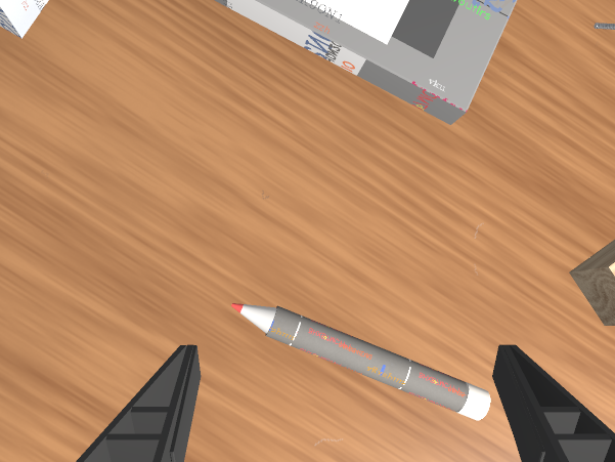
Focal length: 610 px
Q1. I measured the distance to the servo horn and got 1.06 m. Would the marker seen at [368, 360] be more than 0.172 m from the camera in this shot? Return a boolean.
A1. True

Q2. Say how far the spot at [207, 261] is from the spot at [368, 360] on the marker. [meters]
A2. Roughly 0.084 m.

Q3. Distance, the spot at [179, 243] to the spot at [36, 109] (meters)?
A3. Roughly 0.089 m.

